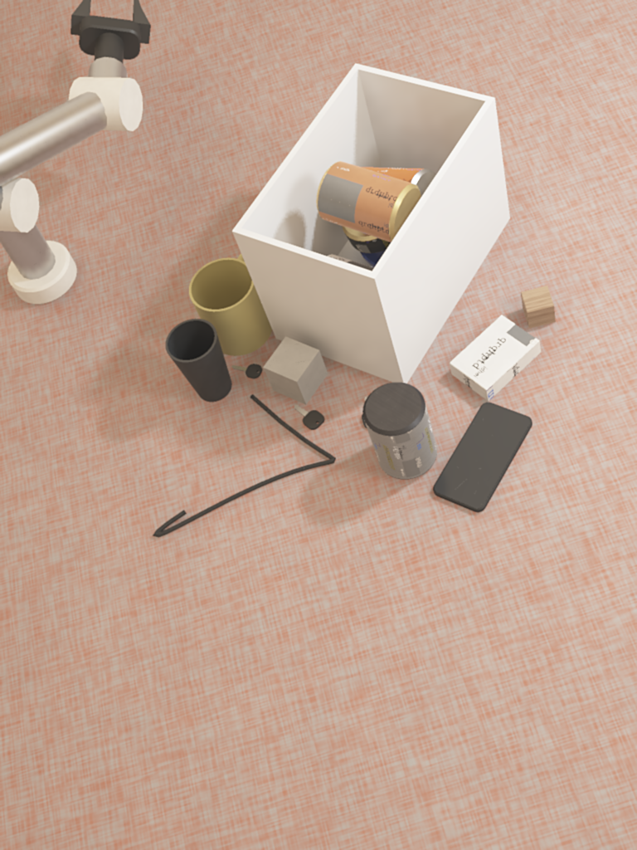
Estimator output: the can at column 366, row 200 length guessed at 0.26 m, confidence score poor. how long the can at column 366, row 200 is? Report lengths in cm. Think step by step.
Distance ≈ 148.3 cm
Endpoints: (318, 185), (409, 215)
Size in the image = √((409 − 318)² + (215 − 185)²) = 96 px
Focal length ≈ 1240 px
True size = distance × size in the image ÷ focal length = 148.3 × 96 ÷ 1240 = 11.5 cm
